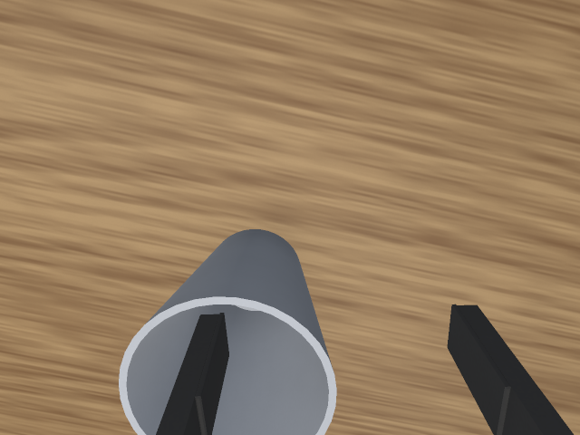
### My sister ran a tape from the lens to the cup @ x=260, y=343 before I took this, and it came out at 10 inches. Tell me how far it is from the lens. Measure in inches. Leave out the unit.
10

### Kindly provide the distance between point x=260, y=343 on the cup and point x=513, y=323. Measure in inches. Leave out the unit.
7.1

